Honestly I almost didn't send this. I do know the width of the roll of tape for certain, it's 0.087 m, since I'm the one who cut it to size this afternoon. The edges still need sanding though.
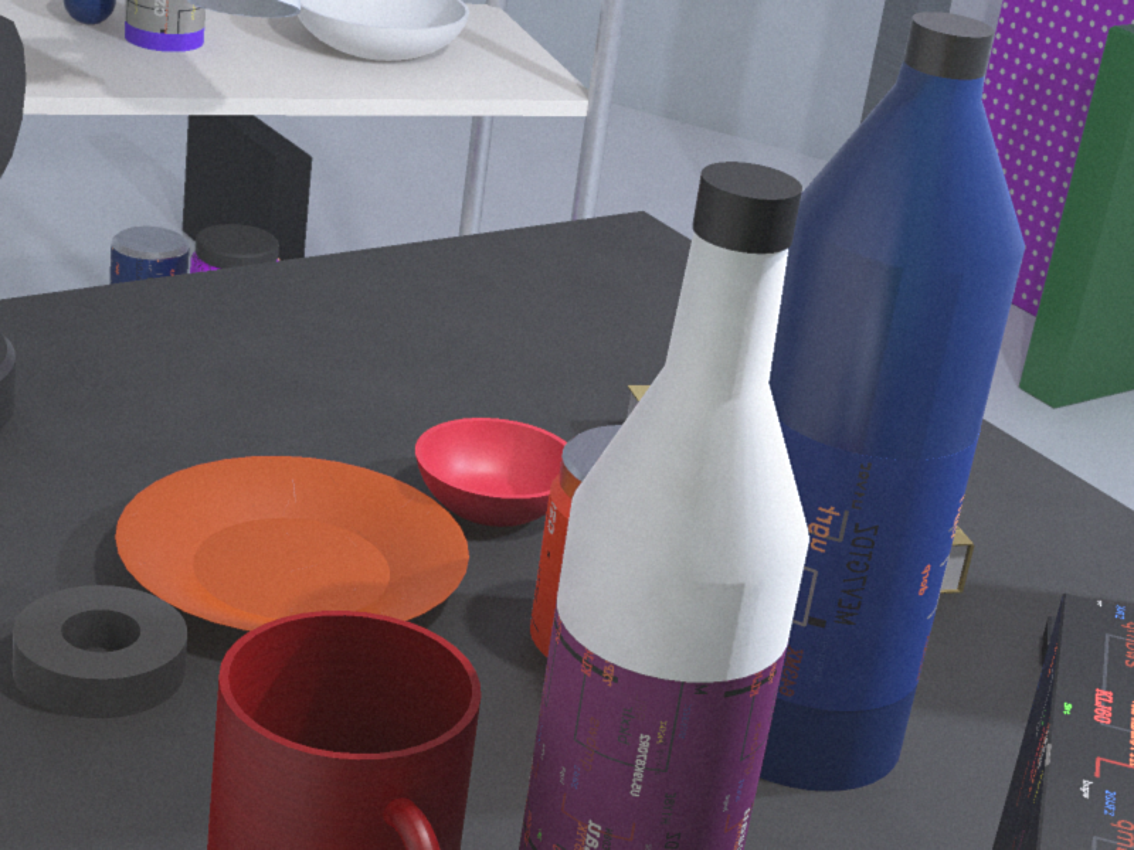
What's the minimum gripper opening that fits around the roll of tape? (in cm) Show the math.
Physical span = 8.7 cm (as stated)
There's nothing to calculate: the width is 8.7 cm.
